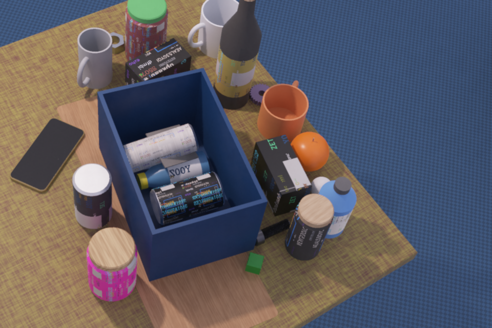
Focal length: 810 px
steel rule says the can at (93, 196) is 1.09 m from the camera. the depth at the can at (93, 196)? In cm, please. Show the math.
Depth ≈ 109.0 cm (from the question)
So the depth is 109.0 cm.
